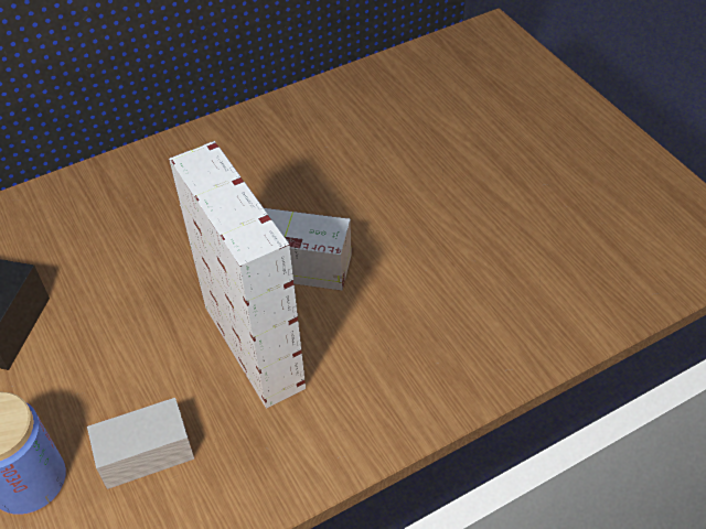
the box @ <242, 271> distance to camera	35.2 inches
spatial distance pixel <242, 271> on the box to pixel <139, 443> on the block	10.4 inches
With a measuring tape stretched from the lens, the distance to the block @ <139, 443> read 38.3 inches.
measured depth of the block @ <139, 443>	38.3 inches
